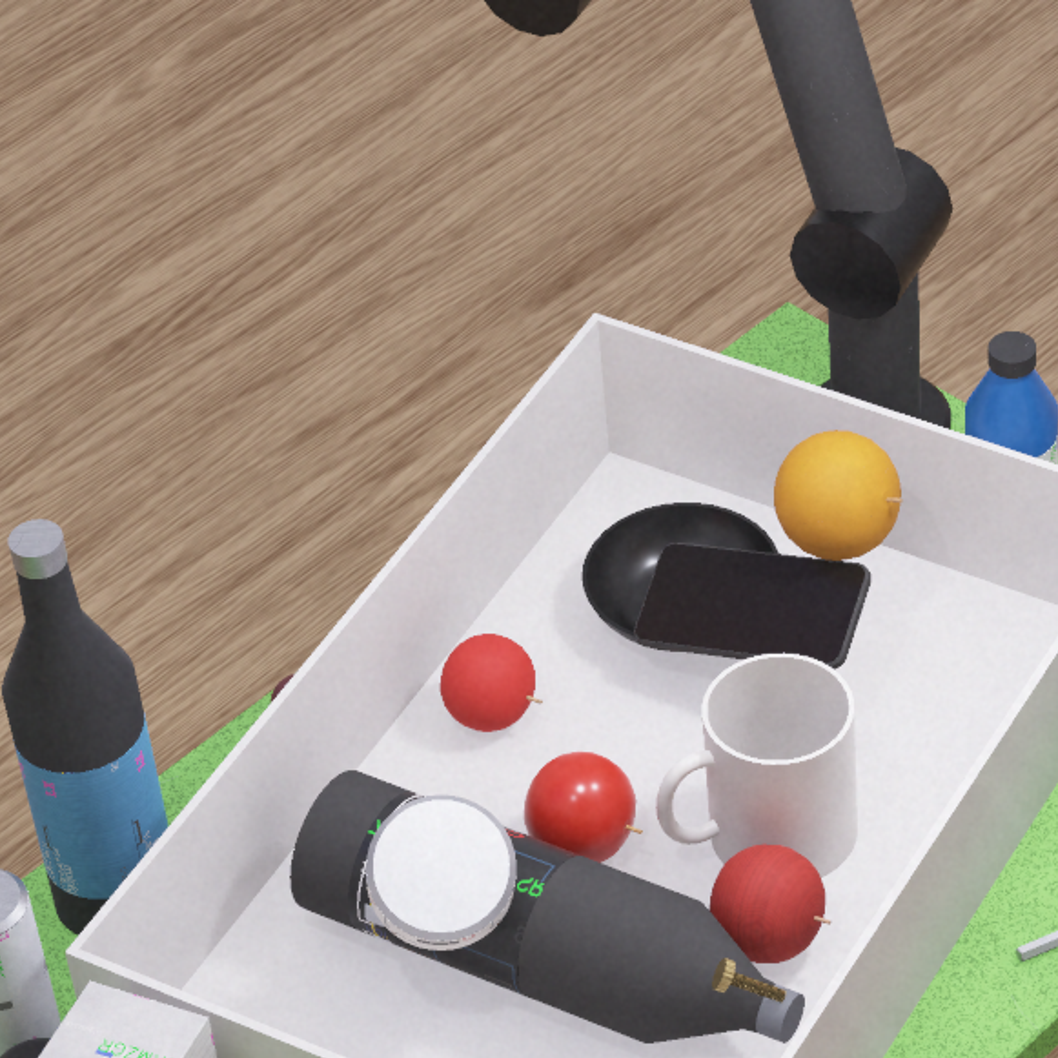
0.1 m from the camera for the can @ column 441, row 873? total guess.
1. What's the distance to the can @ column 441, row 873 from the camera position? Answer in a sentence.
The z-distance from the camera to the can @ column 441, row 873 is 2.31 m.
